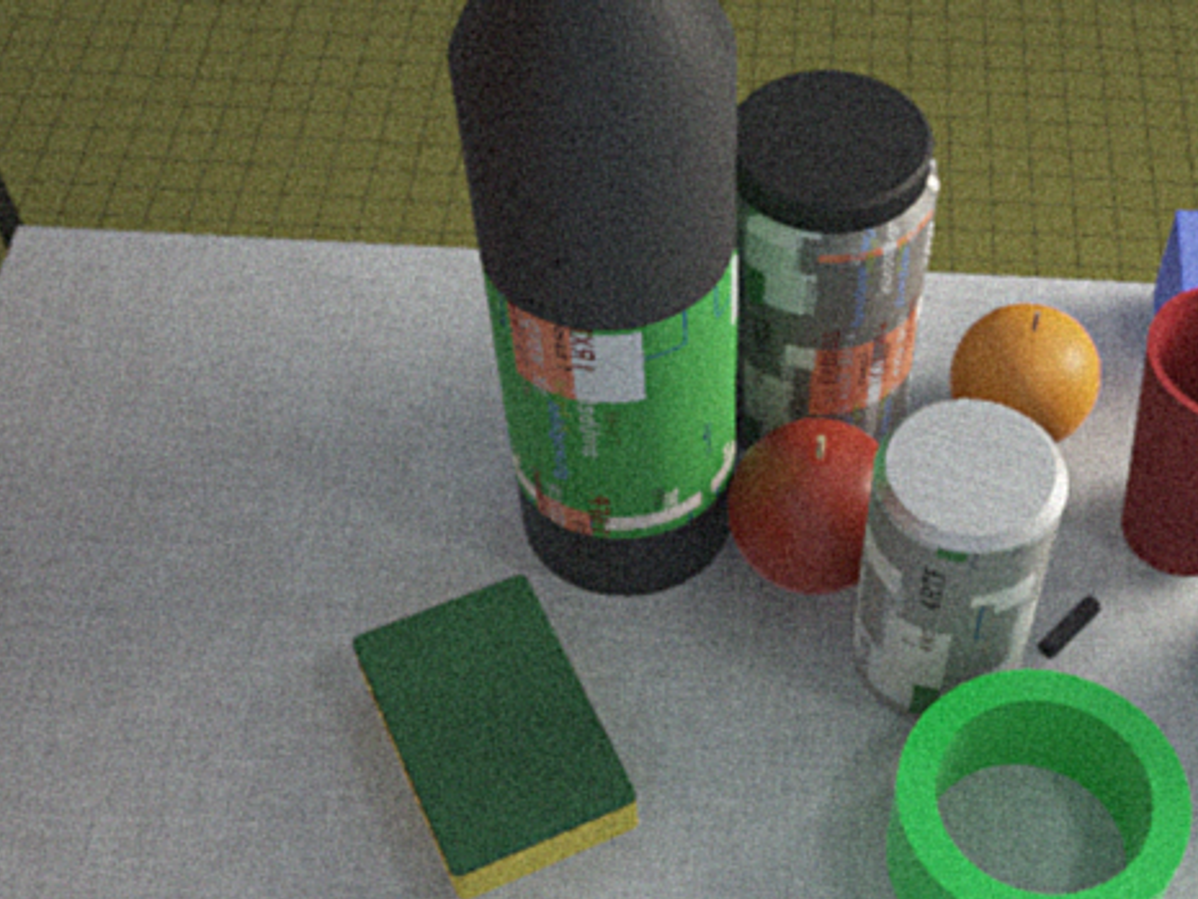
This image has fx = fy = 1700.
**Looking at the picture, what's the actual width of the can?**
2.5 inches

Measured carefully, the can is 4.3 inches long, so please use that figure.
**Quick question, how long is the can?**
4.3 inches

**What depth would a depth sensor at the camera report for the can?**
21.9 inches

